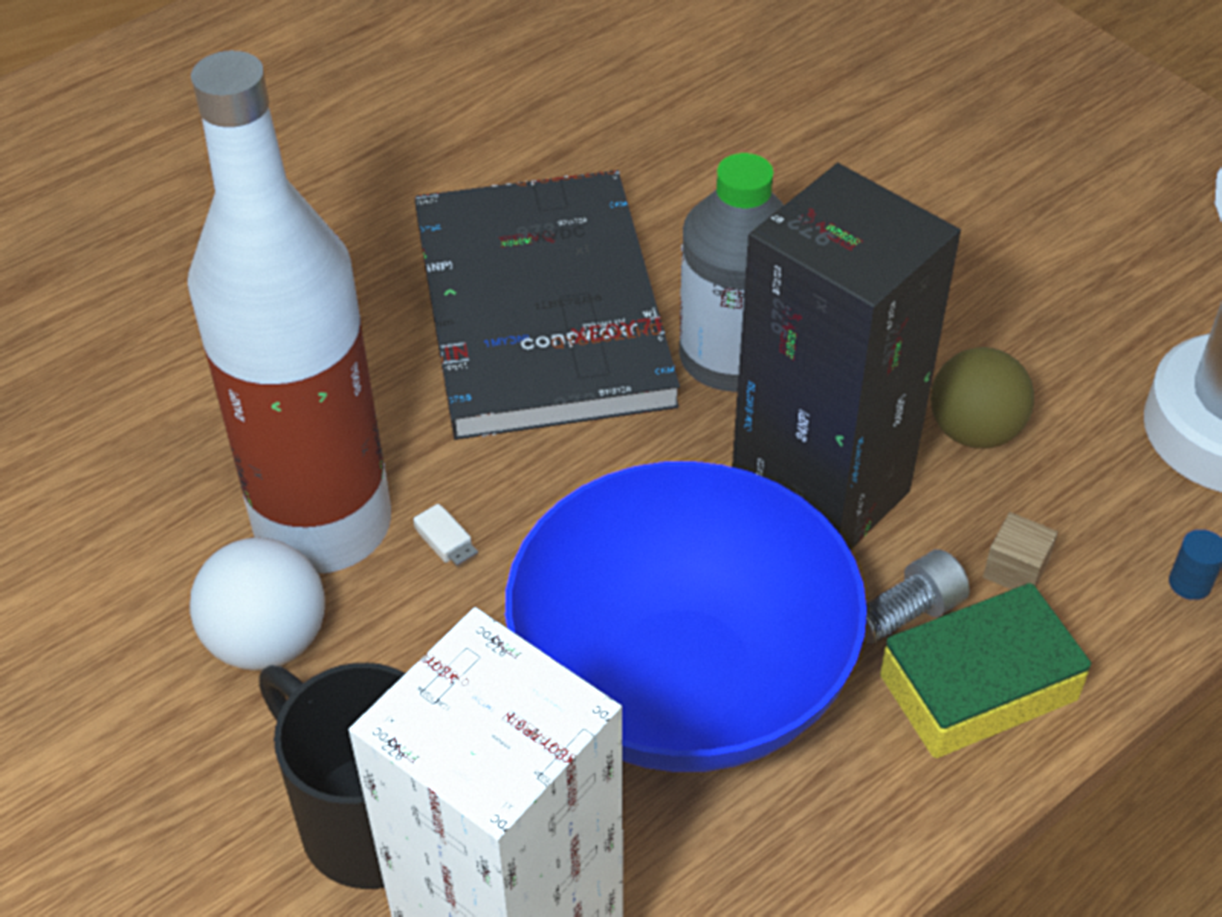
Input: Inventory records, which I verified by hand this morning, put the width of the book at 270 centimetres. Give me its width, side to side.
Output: It looks closer to 13.1 centimetres, so I'd double-check that 270 centimetres.
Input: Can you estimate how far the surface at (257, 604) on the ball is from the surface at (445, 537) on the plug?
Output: My estimate is 12.5 centimetres.
